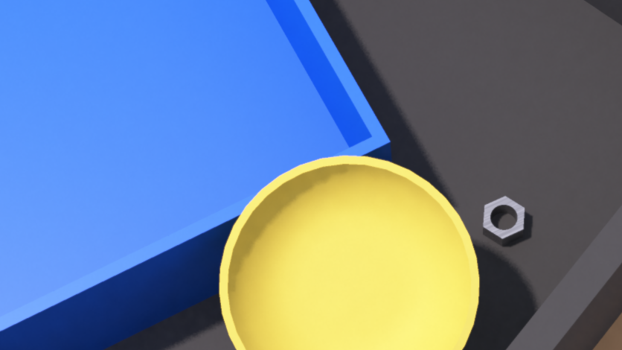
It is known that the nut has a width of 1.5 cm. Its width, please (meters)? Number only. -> 0.015
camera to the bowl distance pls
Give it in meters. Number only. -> 0.71
